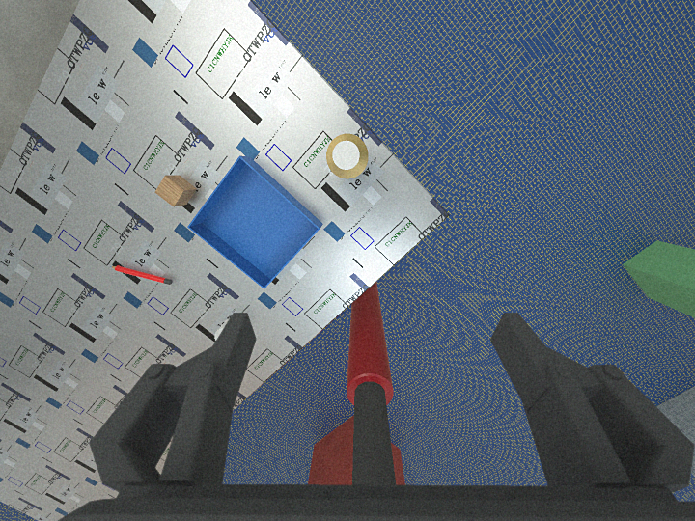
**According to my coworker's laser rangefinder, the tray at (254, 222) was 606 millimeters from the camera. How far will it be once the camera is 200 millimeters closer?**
406 millimeters.

